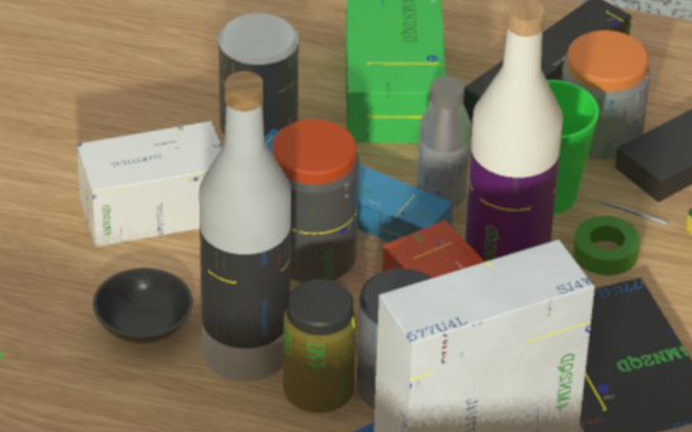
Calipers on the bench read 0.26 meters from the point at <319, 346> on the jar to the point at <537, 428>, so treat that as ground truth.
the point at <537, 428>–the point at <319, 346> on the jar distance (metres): 0.26
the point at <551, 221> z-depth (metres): 3.31
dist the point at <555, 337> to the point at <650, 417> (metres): 0.25
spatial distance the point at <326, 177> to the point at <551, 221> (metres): 0.27
